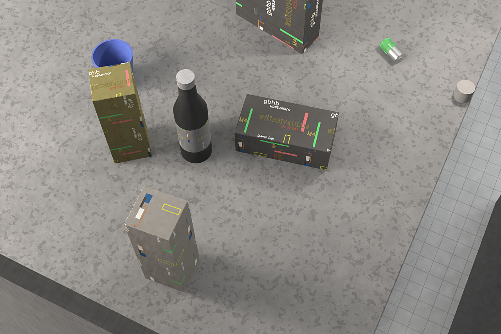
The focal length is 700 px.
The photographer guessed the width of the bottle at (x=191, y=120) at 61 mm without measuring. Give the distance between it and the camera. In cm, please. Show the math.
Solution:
True size ≈ 5.8 cm
Edge pixels: (174, 118), (207, 113)
Size in the image = sqrt((207 - 174)^2 + (118 - 113)^2) = 33 px
Depth = focal length * true size / size in the image = 700 * 5.8 / 33 = 123.0 cm
